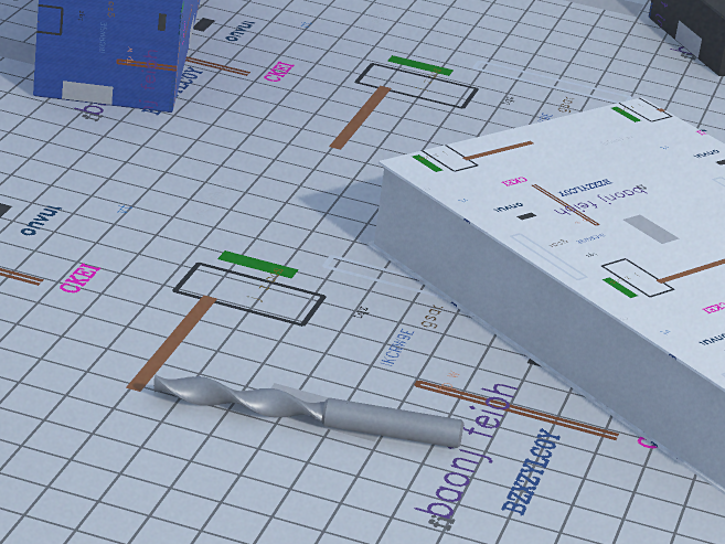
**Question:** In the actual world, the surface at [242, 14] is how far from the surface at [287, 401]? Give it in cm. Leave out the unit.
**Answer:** 34.4

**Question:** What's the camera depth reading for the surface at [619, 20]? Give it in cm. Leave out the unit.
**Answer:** 111.1

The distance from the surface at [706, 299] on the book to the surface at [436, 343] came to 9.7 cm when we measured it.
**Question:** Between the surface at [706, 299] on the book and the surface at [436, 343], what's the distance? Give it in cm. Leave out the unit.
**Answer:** 9.7

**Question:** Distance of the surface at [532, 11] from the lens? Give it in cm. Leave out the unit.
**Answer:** 110.7

